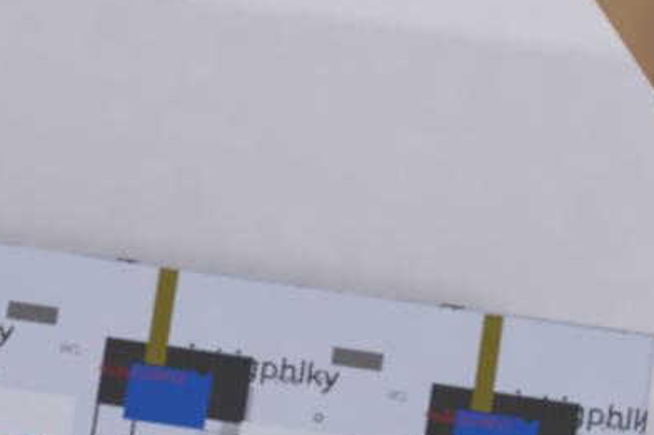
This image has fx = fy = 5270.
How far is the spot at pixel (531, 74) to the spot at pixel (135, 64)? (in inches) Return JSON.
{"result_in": 2.6}
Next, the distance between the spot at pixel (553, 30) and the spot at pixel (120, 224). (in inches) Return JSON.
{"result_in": 3.1}
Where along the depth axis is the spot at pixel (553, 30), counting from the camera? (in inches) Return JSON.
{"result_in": 34.8}
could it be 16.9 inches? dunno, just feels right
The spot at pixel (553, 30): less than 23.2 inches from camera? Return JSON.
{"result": false}
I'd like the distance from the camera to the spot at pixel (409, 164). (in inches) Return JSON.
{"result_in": 34.5}
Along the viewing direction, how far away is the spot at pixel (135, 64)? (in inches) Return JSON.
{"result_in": 34.7}
